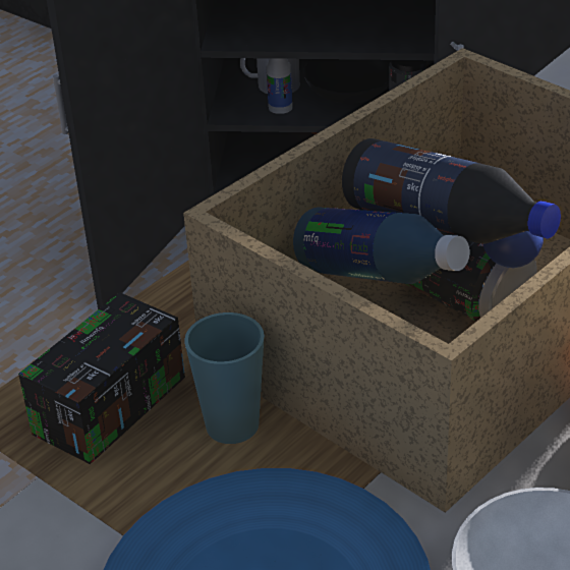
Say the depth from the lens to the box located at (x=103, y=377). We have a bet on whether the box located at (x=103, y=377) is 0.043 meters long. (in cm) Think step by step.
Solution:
Physical span ≈ 15.9 cm
Opposite edges: (35, 436), (169, 314)
Span in the image = √((169 - 35)² + (436 - 314)²) = 181 px
Focal length ≈ 1320 px
Distance from the camera = focal length × physical span / span in the image = 1320 × 15.9 / 181 = 116.0 cm
